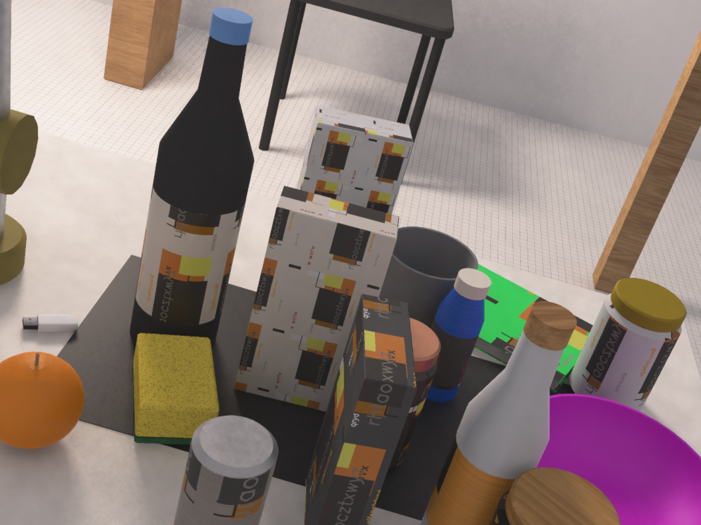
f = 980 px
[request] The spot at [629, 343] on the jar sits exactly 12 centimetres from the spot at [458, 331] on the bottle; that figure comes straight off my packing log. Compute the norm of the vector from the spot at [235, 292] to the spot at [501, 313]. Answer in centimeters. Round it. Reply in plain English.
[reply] I get 20 centimetres.
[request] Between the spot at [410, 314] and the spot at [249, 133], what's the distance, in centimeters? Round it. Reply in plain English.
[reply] It comes to 140 centimetres.
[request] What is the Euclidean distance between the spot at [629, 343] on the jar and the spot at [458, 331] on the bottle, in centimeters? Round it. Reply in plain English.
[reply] It's 12 centimetres, as stated.
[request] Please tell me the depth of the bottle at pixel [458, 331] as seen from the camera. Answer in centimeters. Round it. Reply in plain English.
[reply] 62 centimetres from the camera.
